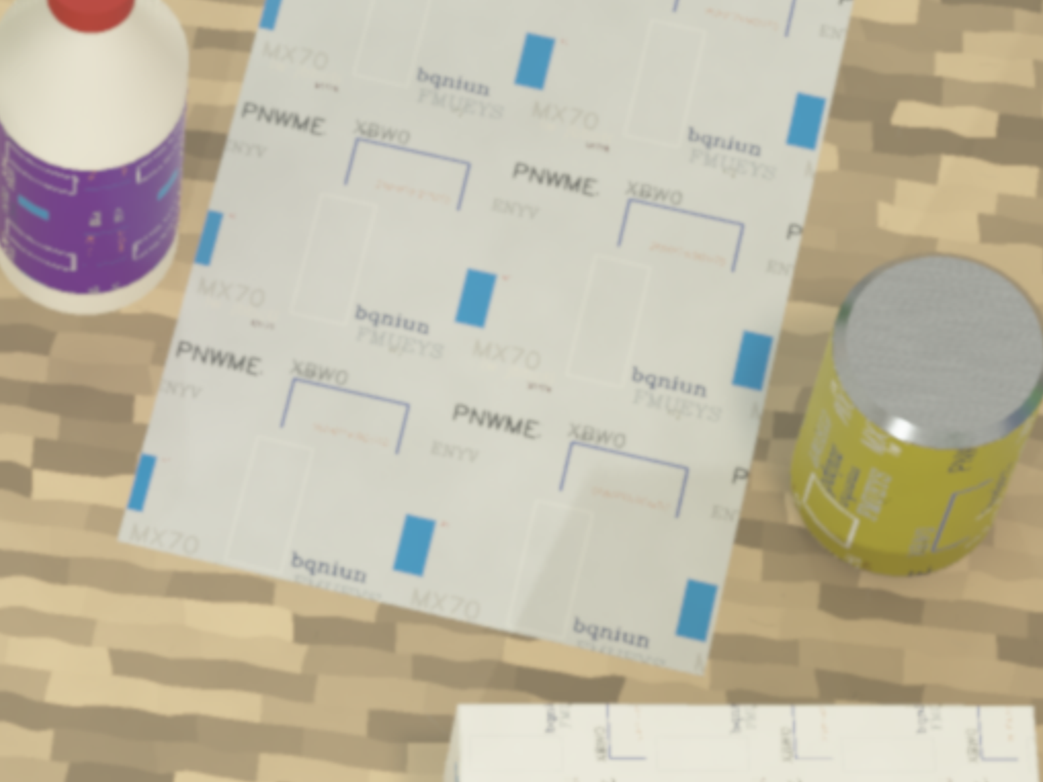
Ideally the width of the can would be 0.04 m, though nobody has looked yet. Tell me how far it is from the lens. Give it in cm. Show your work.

Real size ≈ 7.2 cm
Endpoints: (815, 380), (1021, 448)
Size in the image = √((1021 − 815)² + (448 − 380)²) = 217 px
Focal length ≈ 5140 px
Distance = focal length × real size / size in the image = 5140 × 7.2 / 217 = 170.5 cm
